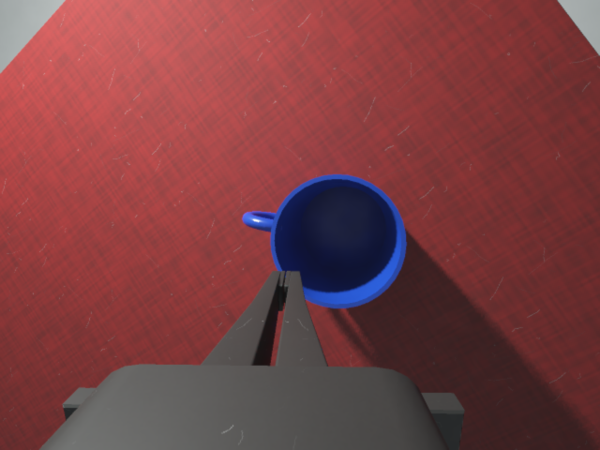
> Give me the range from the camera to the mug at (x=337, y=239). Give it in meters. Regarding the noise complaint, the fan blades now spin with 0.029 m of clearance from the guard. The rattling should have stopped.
0.288
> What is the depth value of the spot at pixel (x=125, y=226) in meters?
0.339
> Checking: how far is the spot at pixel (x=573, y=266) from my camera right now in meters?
0.253
